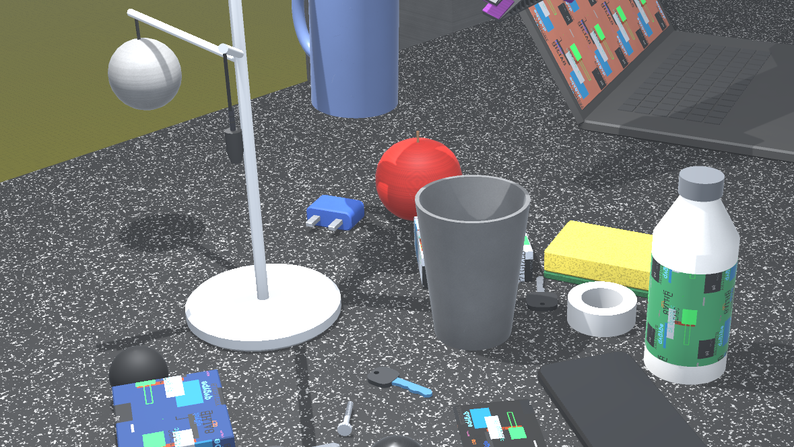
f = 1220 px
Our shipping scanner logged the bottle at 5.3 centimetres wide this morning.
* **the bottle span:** 14.2 centimetres.
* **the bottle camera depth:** 75.3 centimetres.
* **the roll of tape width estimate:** 4.7 centimetres.
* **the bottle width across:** 5.3 centimetres.
